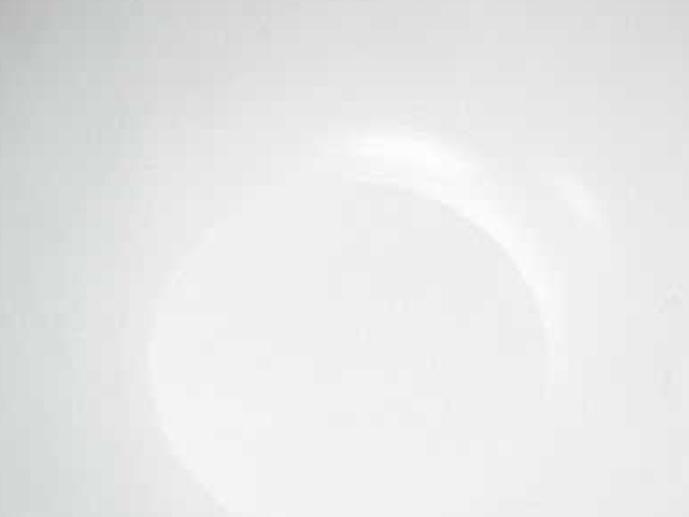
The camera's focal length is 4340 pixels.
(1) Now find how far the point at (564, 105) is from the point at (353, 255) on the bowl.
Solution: 3.8 centimetres.
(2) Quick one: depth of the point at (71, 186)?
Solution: 63.1 centimetres.
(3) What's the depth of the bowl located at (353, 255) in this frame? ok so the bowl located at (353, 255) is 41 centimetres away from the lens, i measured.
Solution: 41 centimetres.
